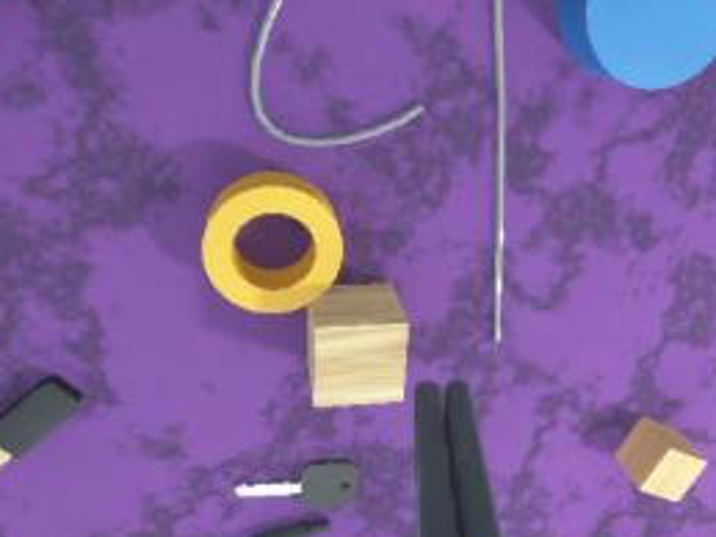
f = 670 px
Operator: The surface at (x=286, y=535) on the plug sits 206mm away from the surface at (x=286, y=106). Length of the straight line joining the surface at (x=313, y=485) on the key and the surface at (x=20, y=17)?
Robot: 228mm
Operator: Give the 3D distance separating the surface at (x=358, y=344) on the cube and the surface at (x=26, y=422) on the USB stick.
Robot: 140mm
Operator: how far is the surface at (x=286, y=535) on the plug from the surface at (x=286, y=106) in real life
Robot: 206mm
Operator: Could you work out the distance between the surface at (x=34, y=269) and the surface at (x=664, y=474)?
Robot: 303mm
